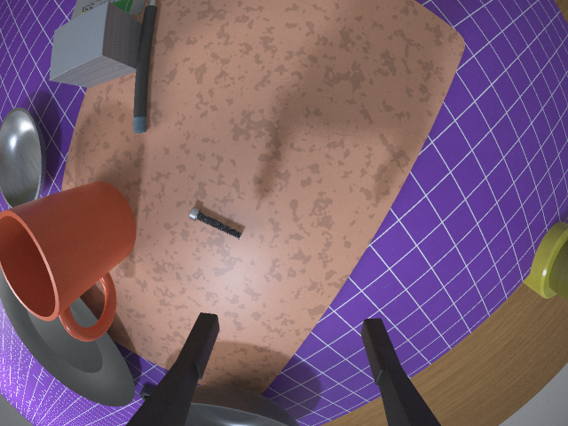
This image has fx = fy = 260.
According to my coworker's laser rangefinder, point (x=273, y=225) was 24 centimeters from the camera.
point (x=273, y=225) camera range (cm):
24
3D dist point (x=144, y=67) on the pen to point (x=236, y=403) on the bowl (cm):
35.5
